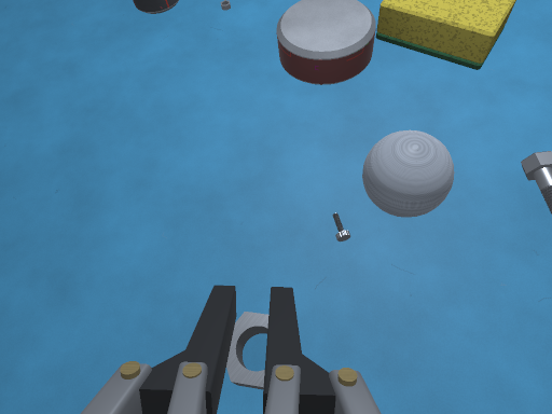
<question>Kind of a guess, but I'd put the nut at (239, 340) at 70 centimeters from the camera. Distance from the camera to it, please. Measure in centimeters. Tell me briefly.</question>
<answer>The nut at (239, 340) sits about 22.5 cm away.</answer>
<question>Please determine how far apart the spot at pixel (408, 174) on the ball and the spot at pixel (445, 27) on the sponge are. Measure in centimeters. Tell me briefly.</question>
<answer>About 16.8 cm apart.</answer>
